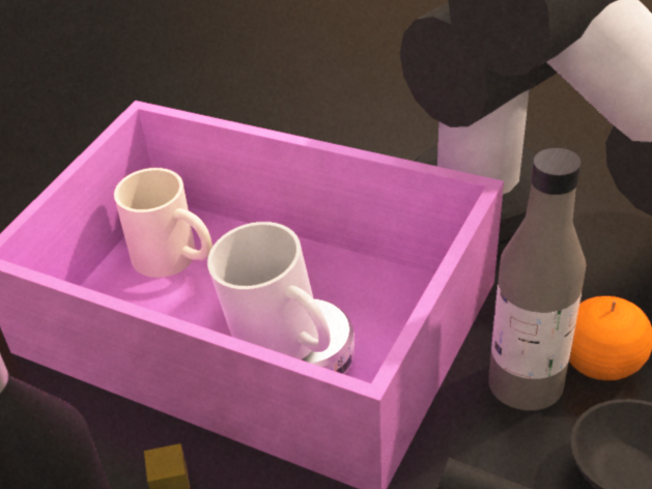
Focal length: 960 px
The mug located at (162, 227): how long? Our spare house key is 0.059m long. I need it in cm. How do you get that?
Depth ≈ 95.5 cm
Edges: (132, 173), (180, 269)
Size in the image = √((180 - 132)² + (269 - 173)²) = 107 px
Real size = depth · size in the image / focal length = 95.5 · 107 / 960 = 10.6 cm
